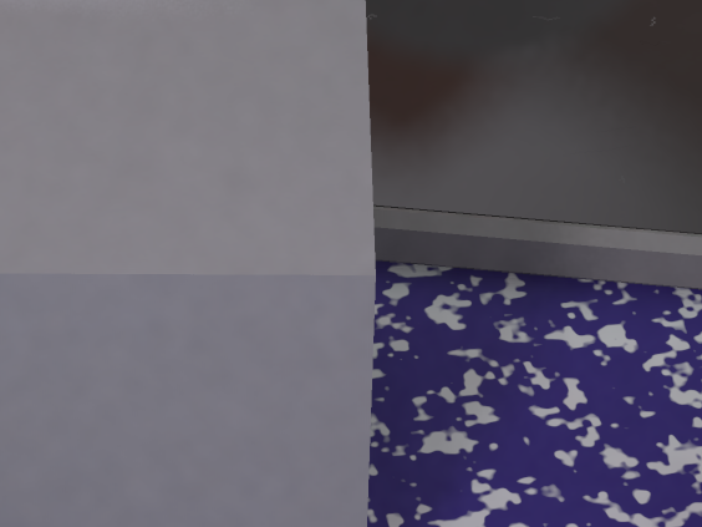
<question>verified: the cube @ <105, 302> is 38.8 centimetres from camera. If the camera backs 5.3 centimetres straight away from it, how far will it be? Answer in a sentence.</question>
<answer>Going by the figure you gave, it's 44.1 centimetres.</answer>
